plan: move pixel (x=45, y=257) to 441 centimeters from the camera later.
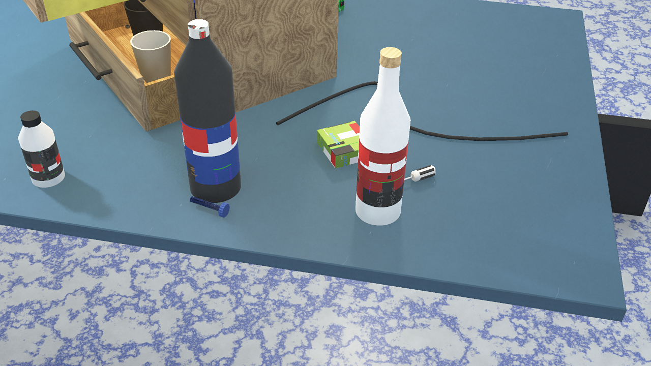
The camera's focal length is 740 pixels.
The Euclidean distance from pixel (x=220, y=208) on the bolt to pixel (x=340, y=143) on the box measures 26 centimeters.
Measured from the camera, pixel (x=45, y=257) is 232 centimeters away.
